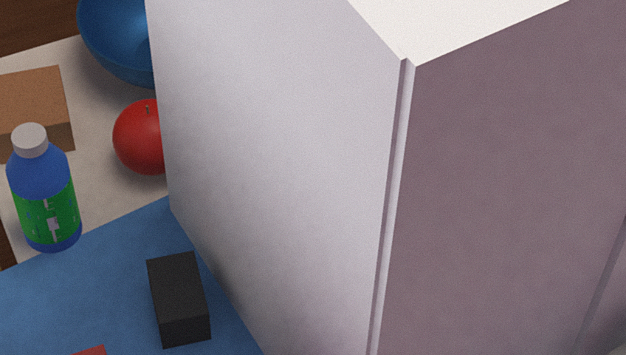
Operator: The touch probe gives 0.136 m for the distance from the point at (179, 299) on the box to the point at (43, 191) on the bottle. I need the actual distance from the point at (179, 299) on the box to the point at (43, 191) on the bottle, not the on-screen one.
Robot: 0.136 m.
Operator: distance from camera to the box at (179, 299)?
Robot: 0.871 m.
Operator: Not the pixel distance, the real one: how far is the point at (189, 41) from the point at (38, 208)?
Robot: 0.24 m.
